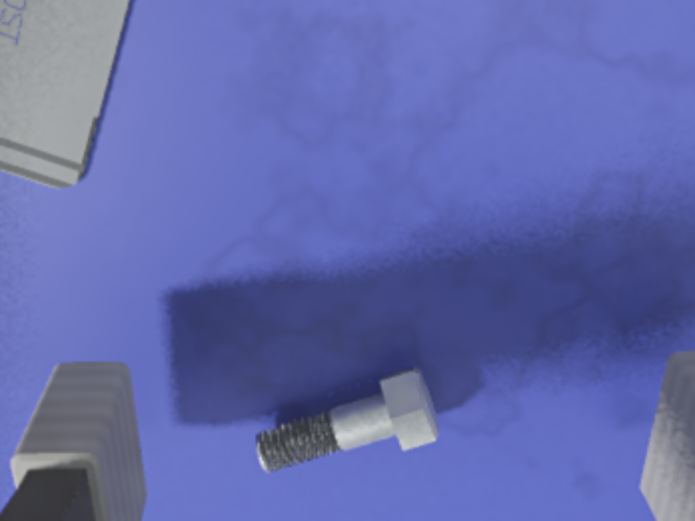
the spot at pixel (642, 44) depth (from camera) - 9.4 centimetres
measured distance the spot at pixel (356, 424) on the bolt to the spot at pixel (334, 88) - 4.4 centimetres
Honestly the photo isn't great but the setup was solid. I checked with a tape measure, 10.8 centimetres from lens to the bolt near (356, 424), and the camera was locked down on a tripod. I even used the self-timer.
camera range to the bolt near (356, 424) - 10.8 centimetres
